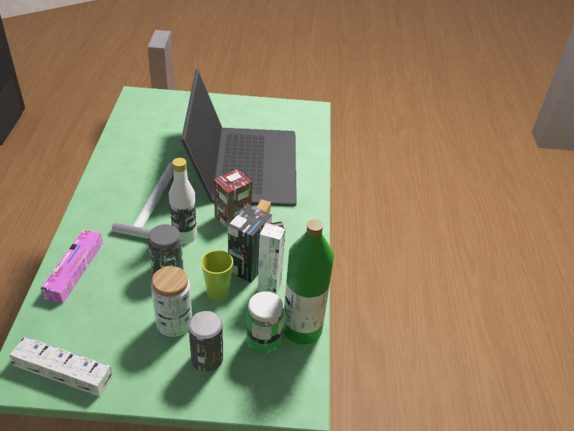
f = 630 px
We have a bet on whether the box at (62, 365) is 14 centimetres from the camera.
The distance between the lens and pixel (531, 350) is 235 centimetres.
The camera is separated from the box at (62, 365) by 122 centimetres.
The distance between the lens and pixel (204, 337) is 119 centimetres.
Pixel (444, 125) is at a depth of 342 centimetres.
